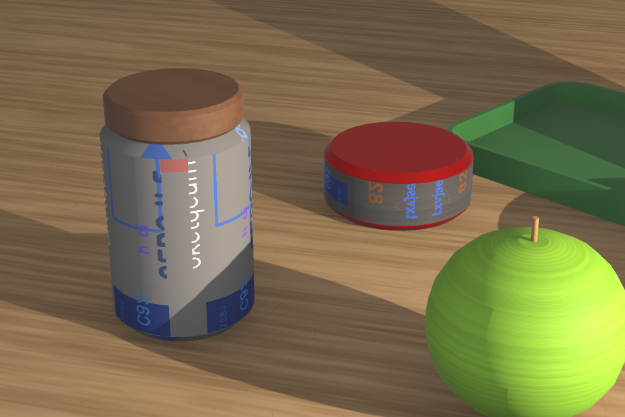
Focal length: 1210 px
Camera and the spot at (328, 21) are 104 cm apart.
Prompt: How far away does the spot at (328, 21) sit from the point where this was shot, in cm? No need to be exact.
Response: 104 cm

